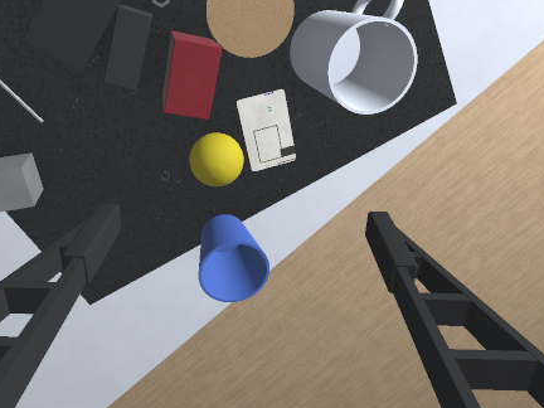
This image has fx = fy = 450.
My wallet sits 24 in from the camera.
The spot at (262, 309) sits 68 in from the camera.
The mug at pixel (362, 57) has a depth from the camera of 19 in.
